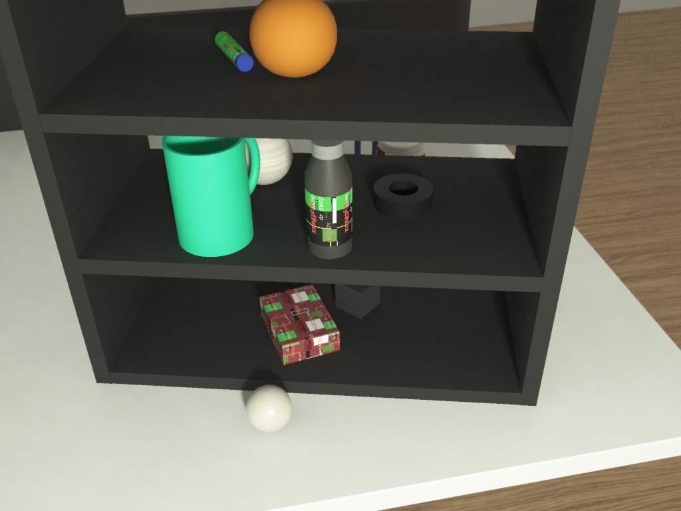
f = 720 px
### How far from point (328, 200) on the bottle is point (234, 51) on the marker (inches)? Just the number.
6.9

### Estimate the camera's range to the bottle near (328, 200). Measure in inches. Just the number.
26.3

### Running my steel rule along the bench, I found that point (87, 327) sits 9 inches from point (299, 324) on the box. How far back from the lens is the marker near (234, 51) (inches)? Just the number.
27.6

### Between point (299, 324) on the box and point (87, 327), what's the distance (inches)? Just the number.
9

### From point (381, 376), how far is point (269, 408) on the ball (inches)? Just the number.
5.4

